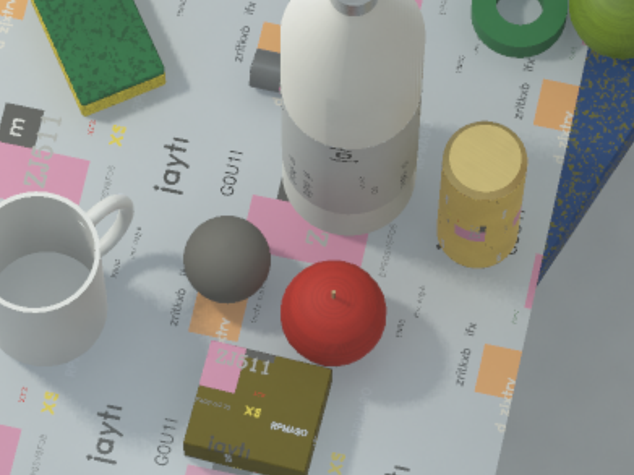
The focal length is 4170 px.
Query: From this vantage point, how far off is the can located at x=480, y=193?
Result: around 260 centimetres
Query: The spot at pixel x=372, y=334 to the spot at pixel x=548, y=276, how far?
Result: around 87 centimetres
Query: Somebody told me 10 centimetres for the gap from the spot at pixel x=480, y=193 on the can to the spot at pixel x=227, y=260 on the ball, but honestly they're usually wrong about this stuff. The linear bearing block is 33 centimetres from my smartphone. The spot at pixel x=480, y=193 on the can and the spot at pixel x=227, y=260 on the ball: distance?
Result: around 18 centimetres
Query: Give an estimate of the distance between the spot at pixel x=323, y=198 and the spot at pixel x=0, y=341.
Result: around 23 centimetres
